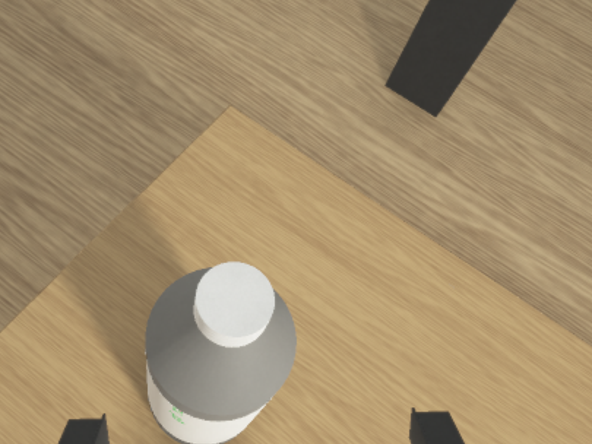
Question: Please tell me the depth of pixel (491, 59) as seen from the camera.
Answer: 195.9 centimeters

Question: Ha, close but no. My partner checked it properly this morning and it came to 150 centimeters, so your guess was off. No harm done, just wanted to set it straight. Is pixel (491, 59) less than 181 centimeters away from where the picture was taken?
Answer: yes

